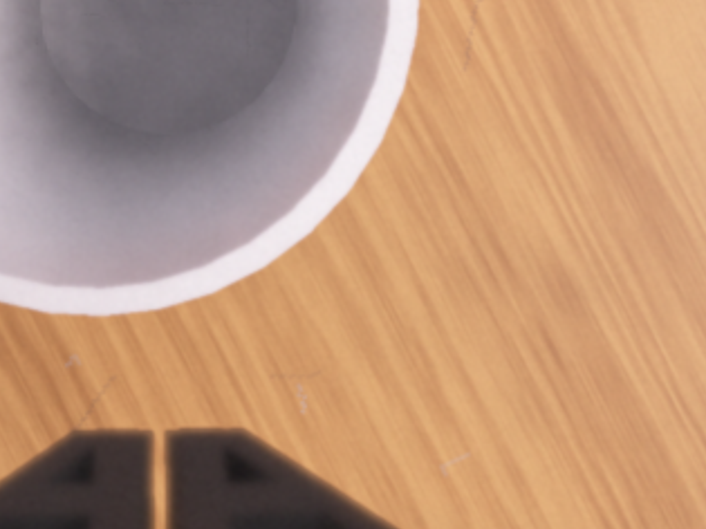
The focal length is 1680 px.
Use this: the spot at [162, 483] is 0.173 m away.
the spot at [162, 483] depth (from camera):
0.173 m
